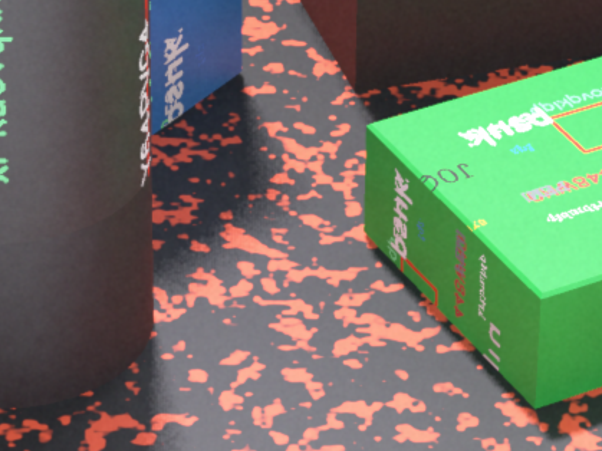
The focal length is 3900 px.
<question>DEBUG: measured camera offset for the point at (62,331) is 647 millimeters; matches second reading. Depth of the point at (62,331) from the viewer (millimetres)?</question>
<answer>647</answer>
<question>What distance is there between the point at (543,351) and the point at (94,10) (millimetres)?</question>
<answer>96</answer>
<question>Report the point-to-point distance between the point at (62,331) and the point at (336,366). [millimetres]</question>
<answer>49</answer>
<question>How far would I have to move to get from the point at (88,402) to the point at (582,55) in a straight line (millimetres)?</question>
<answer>142</answer>
